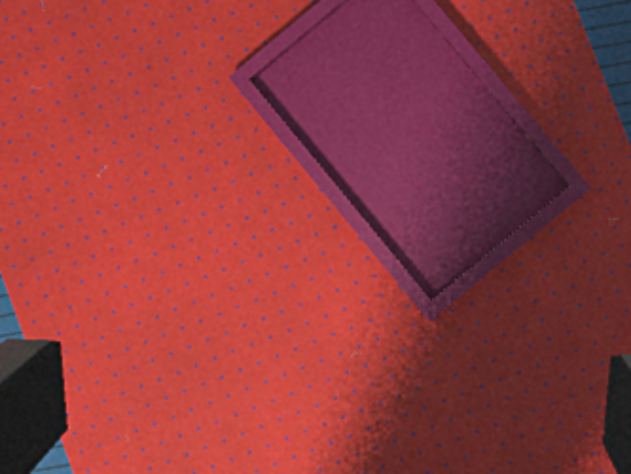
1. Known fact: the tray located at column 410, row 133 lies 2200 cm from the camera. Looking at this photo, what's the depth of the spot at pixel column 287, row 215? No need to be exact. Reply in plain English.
The camera is 43 cm from the spot at pixel column 287, row 215.
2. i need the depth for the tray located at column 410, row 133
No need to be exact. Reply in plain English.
That 2200 cm doesn't fit this picture. I'd estimate 42 cm.
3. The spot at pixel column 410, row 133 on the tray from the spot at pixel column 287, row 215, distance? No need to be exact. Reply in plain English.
Roughly 8 cm in a straight line.
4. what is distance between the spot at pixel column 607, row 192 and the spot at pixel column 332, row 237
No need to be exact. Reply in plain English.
Close to 15 cm.
